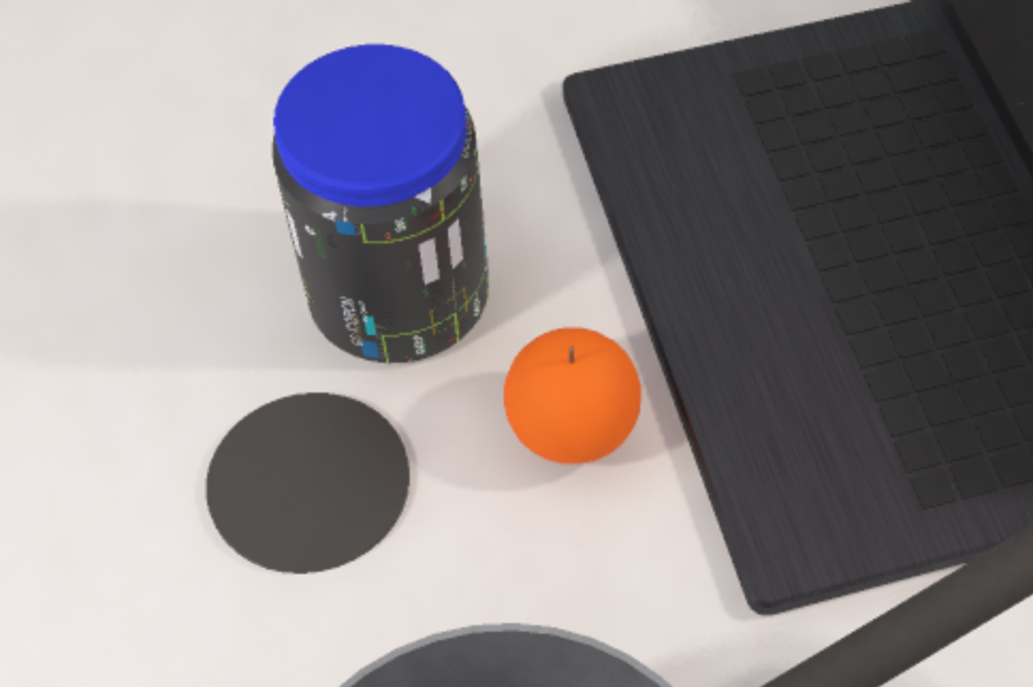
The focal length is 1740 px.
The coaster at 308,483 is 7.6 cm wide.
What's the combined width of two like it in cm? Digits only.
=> 15.2
